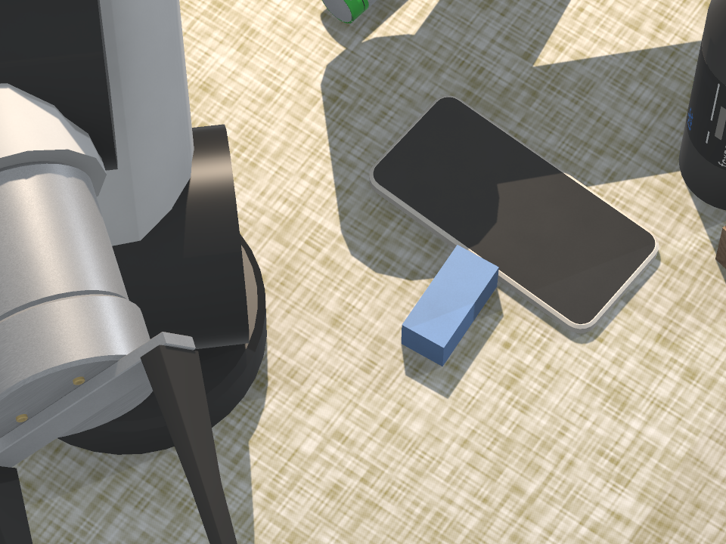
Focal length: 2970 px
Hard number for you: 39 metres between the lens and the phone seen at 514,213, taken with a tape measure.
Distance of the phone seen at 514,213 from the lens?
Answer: I think there's been a mix-up: it looks like 1.561 metres, not 39 metres.
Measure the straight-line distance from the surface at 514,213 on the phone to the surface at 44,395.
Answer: 0.419 metres
